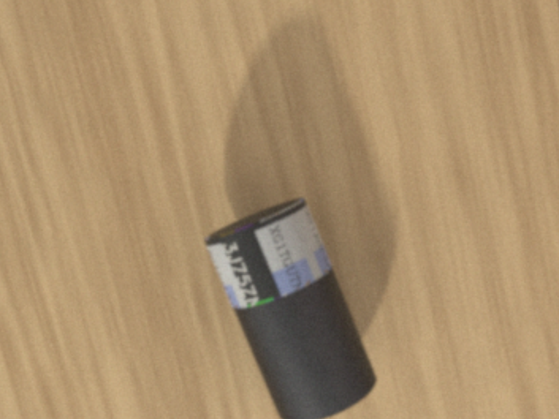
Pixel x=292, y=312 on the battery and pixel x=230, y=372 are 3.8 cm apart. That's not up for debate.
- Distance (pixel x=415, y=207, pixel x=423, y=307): 2.6 cm
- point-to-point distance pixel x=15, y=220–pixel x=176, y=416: 6.7 cm
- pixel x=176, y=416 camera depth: 17.6 cm
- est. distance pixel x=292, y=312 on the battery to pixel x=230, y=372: 3.8 cm
